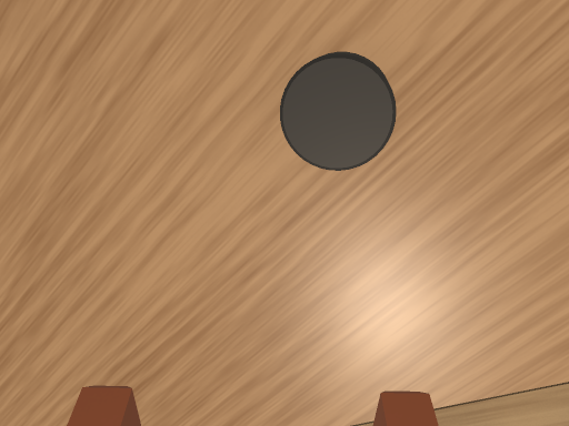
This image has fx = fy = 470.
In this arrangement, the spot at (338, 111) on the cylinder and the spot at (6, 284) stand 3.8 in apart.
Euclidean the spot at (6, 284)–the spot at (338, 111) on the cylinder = 3.8 in.
